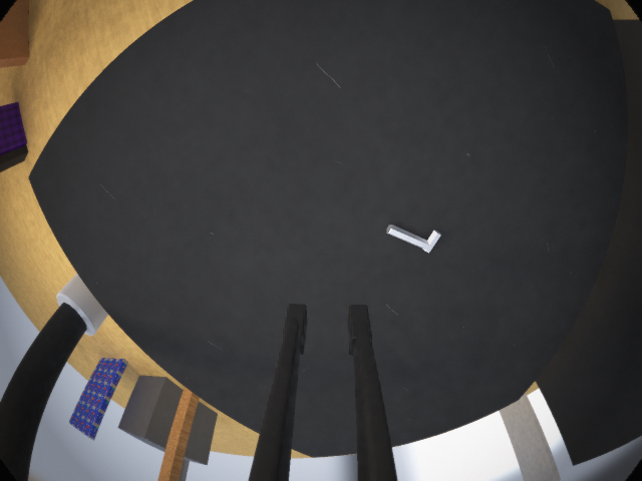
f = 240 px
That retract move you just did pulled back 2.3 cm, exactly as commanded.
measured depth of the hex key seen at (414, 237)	17.7 cm
